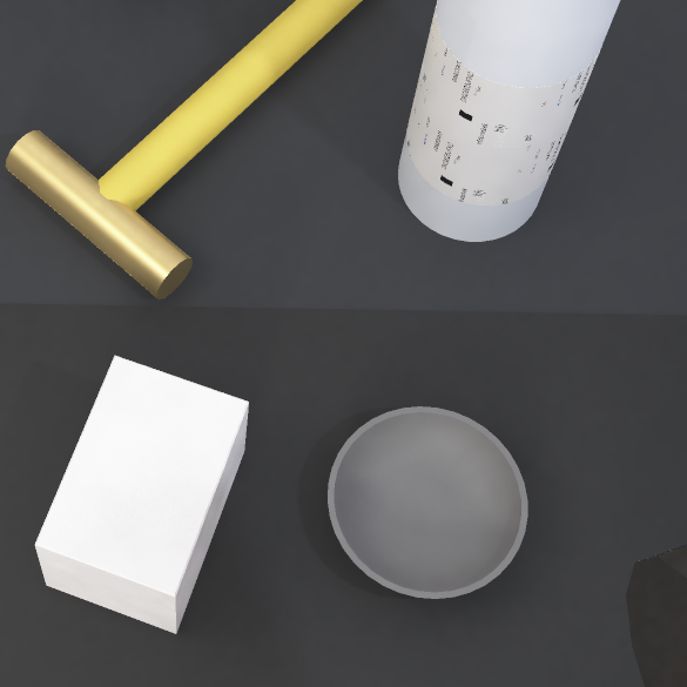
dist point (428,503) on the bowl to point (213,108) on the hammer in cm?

My estimate is 23.3 cm.

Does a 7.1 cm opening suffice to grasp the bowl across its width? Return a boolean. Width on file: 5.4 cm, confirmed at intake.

True

